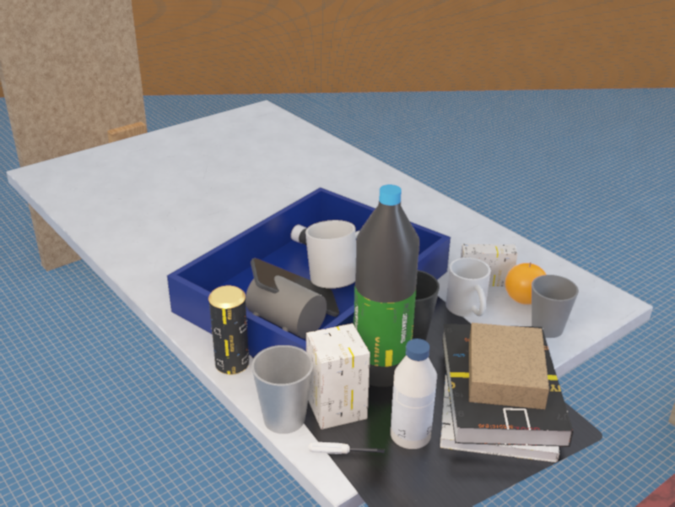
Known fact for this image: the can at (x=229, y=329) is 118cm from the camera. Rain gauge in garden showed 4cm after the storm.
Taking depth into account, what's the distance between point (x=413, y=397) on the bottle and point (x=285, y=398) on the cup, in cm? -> 17.1cm
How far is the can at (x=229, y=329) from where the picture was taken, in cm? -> 118cm
